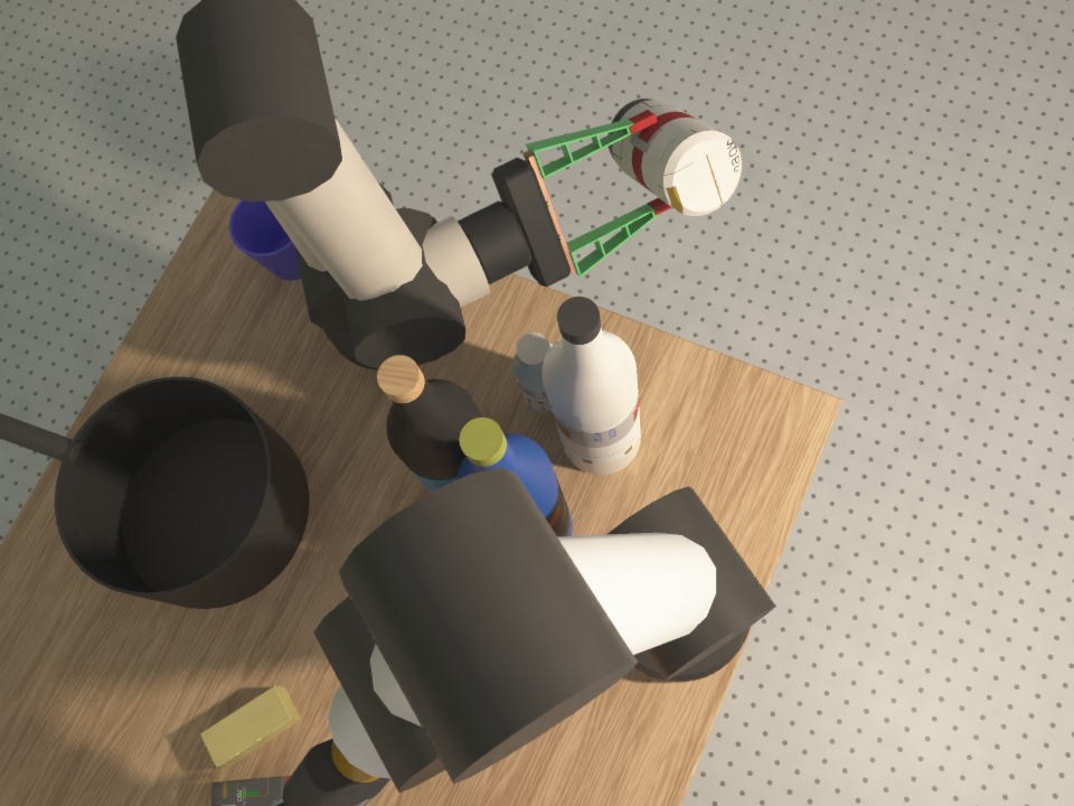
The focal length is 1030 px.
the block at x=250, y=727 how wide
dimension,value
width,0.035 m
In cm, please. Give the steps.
Physical span ≈ 3.5 cm (from the question)
So the width is 3.5 cm.
